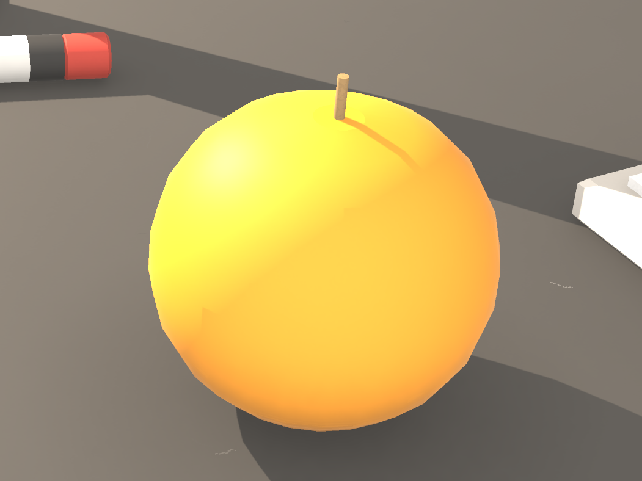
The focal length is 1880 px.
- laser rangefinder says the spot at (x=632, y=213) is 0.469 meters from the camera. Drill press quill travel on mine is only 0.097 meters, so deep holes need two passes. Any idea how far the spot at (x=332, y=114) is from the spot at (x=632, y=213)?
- 0.116 meters
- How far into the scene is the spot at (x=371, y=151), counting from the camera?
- 0.374 meters
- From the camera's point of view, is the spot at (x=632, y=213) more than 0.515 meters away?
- no
